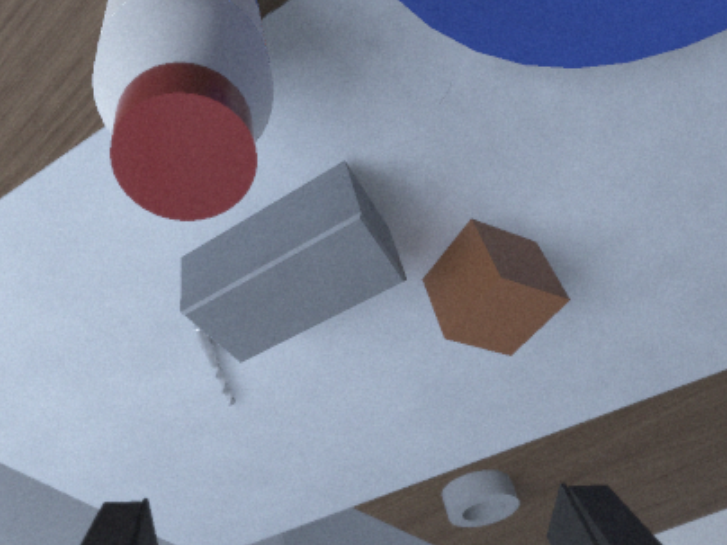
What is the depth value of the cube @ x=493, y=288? roughly 255mm
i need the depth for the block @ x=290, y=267 roughly 229mm
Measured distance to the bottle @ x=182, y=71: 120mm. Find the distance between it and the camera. 120mm
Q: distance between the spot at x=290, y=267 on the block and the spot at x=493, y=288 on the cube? roughly 81mm
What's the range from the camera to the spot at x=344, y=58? roughly 212mm
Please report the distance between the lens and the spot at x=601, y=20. roughly 205mm
